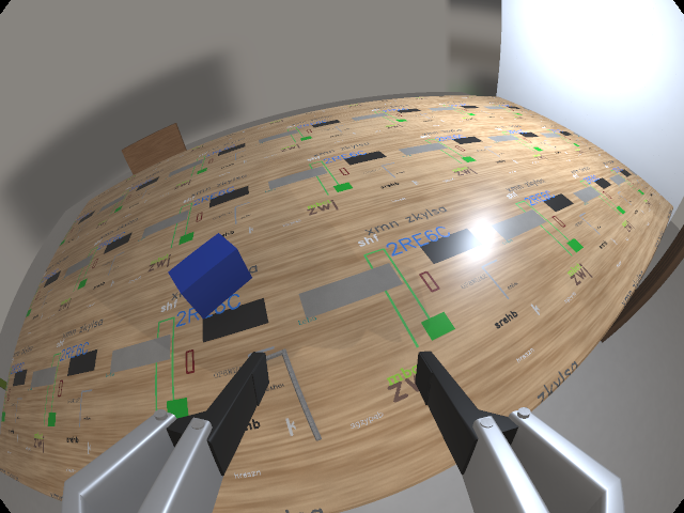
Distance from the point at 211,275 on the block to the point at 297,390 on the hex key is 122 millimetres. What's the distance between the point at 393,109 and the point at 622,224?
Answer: Straight line: 592 millimetres.
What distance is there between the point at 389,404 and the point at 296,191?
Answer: It comes to 290 millimetres.
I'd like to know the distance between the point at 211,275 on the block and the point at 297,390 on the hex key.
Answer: Straight line: 122 millimetres.
